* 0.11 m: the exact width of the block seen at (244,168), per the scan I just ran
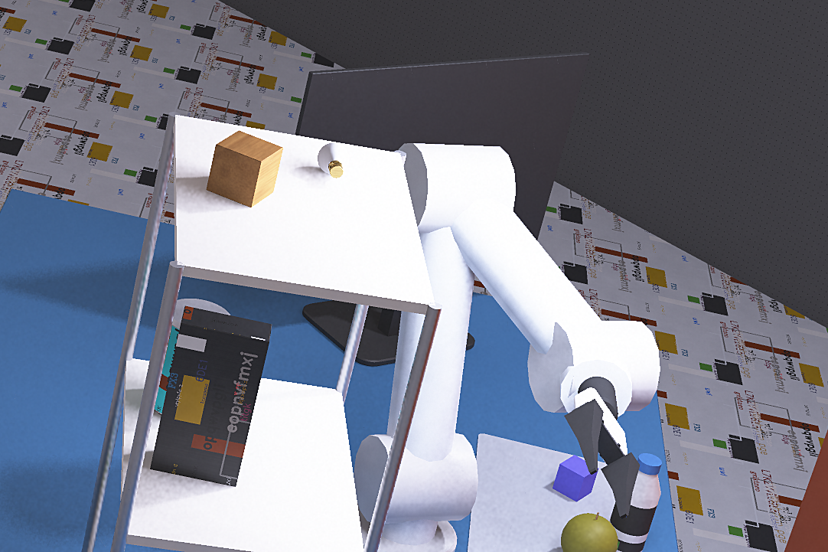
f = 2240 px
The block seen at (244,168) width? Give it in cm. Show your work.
Real size ≈ 11.0 cm (your figure)
No estimate is needed, so the answer is 11.0 cm.
